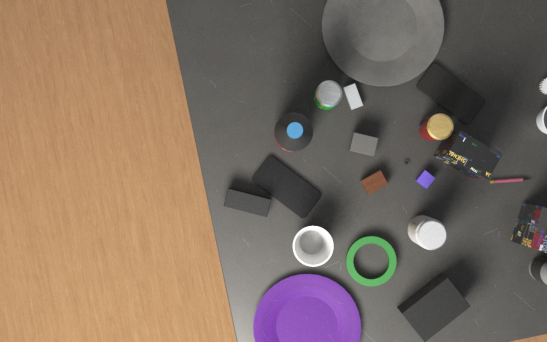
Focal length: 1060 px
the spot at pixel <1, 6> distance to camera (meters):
3.1
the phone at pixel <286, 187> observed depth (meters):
2.3
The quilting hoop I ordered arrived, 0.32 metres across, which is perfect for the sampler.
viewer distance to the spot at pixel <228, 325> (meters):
3.1
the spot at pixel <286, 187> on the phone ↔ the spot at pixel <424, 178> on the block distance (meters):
0.3
